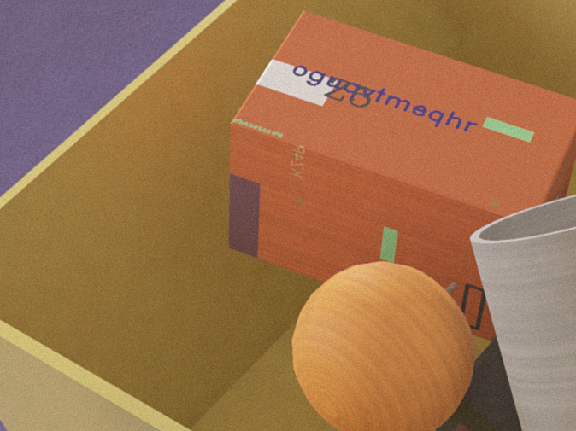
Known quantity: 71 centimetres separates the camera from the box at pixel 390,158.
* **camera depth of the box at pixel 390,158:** 71 centimetres
